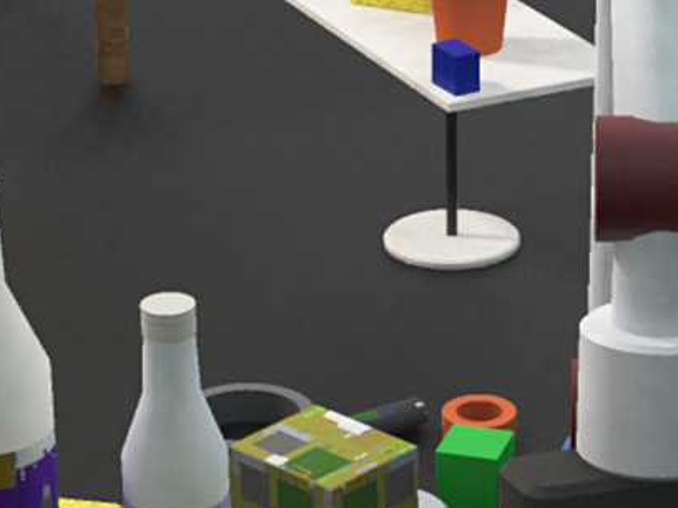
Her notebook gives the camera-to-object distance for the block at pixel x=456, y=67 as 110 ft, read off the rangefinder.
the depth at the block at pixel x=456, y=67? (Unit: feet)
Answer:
That 110 ft doesn't fit this picture. I'd estimate 6.9 ft.
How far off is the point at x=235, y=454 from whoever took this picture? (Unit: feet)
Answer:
~5.1 ft.
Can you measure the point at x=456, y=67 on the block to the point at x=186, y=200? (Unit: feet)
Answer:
~1.2 ft.
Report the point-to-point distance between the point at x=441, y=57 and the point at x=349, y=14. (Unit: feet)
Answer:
~0.6 ft.
